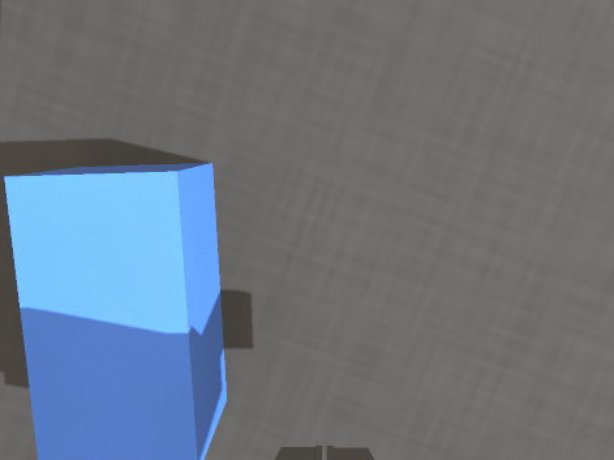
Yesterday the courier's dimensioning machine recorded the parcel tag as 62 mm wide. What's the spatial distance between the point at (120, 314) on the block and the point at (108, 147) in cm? 4.7 cm.
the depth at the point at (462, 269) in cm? 13.7 cm.
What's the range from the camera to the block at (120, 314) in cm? 10.8 cm.
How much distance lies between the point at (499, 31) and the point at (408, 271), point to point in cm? 6 cm.
